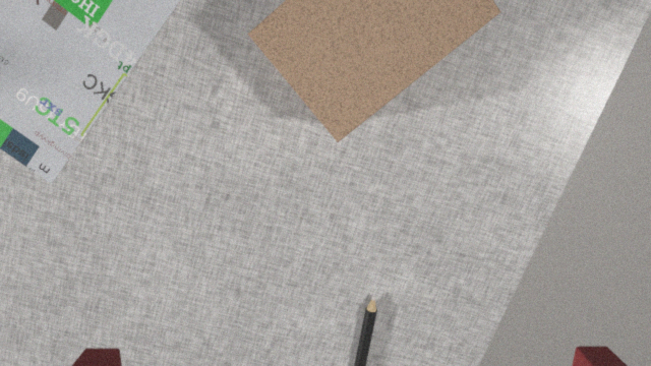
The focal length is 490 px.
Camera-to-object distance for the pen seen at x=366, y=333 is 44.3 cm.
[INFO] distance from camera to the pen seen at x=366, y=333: 44.3 cm
